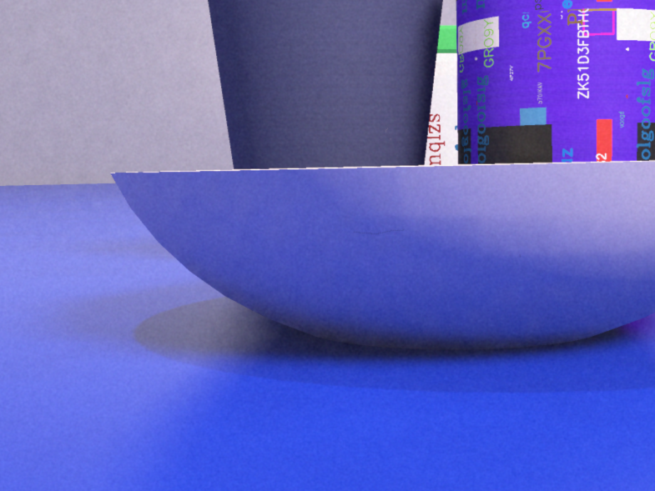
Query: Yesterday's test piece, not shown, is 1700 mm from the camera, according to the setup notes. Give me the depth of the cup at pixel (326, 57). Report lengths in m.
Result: The cup at pixel (326, 57) sits about 0.348 m away.
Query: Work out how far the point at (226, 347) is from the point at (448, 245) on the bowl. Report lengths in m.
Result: Around 0.065 m.
